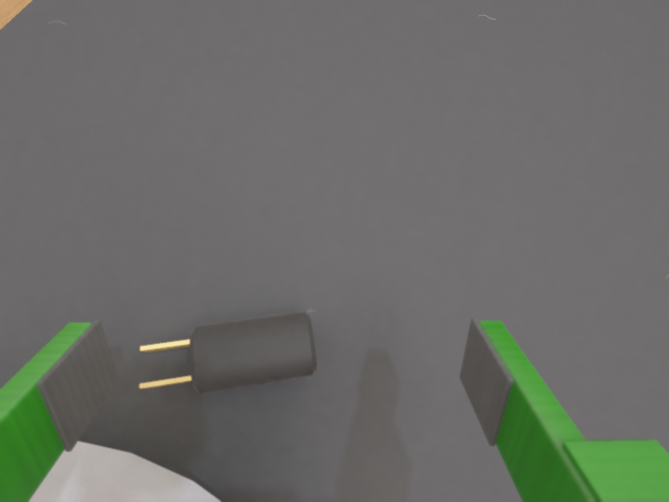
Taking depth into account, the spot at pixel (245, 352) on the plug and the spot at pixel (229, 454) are 41 mm apart.
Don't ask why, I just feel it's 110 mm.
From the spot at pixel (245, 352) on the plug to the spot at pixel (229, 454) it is 41 mm.
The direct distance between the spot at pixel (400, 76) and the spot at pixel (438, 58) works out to 30 mm.
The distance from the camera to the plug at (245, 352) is 130 mm.
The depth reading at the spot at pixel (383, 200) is 183 mm.
